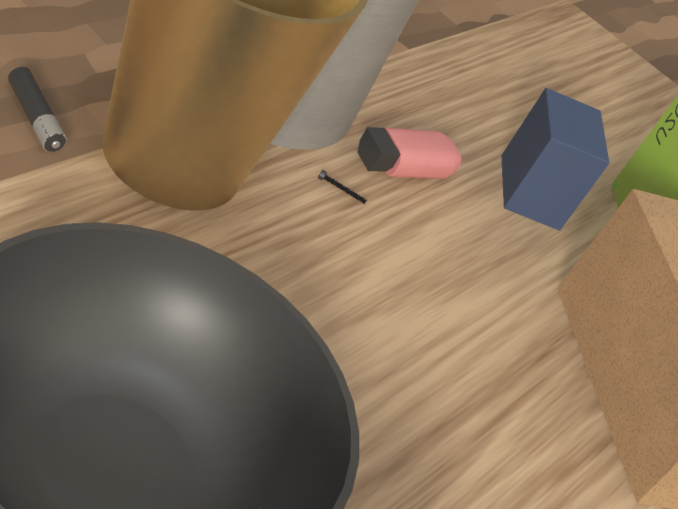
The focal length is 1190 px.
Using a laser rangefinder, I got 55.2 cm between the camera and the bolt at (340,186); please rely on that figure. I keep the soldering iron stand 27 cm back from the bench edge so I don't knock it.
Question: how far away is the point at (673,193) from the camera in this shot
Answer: About 59.9 cm.

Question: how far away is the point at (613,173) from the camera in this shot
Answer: About 67.2 cm.

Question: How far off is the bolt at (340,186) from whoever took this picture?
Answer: 55.2 cm.

